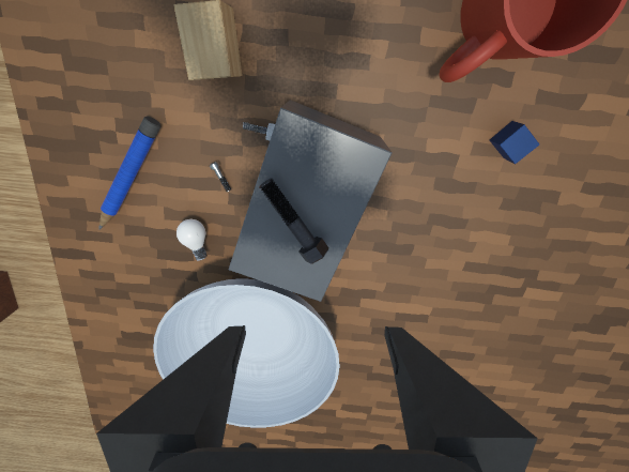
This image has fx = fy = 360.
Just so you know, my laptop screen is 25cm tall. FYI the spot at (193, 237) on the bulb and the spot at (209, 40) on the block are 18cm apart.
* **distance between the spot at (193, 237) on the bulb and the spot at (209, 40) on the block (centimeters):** 18
